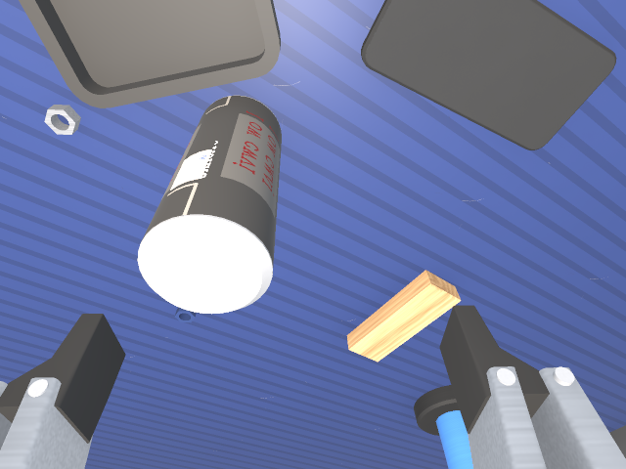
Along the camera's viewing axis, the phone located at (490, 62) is 9 inches out.
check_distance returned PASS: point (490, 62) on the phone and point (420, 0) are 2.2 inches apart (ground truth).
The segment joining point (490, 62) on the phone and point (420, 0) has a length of 2.2 inches.
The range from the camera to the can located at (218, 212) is 5.7 inches.
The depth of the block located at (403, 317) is 13.8 inches.
